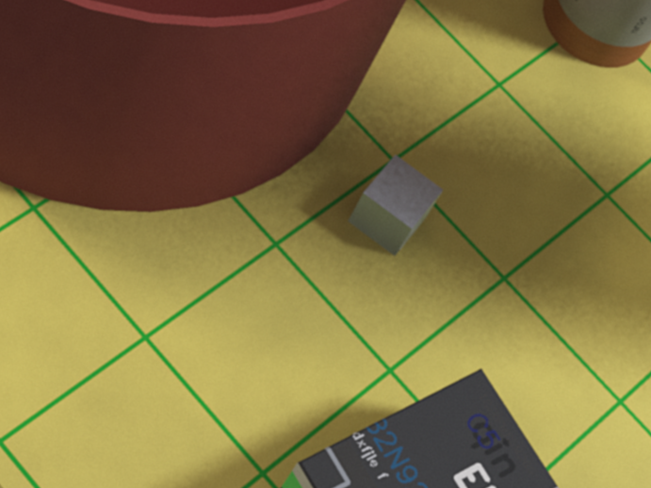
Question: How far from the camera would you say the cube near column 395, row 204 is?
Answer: In camera coordinates, the cube near column 395, row 204 has a depth of 54.2cm.

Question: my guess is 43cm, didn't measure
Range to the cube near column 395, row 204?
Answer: Seen from the camera, the cube near column 395, row 204 lies at a depth of 54.2cm.

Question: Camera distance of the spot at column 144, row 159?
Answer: The range from the camera to the spot at column 144, row 159 is 50.7cm.

